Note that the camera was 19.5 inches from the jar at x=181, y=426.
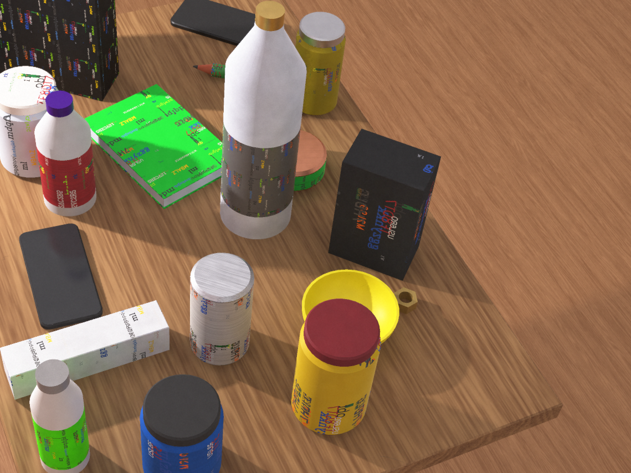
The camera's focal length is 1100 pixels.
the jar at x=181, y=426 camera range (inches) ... 19.5
